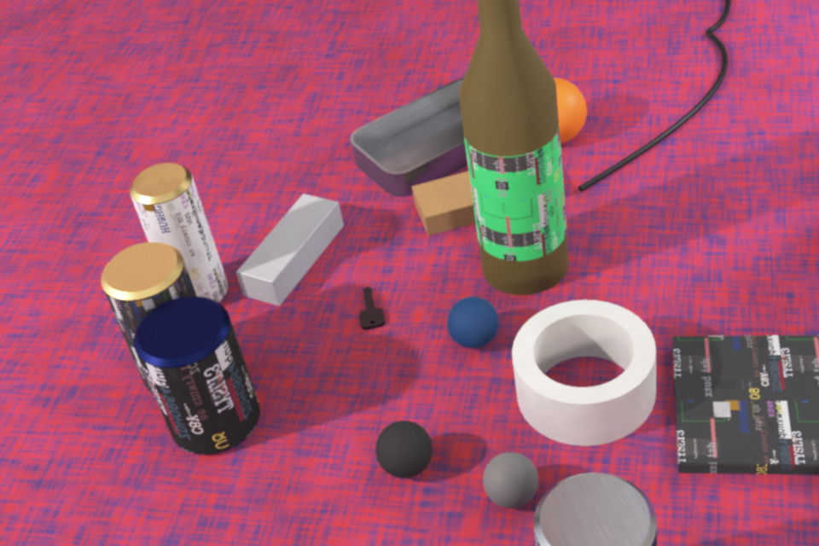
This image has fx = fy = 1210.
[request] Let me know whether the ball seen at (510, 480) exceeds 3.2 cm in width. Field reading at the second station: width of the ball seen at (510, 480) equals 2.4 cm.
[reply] no
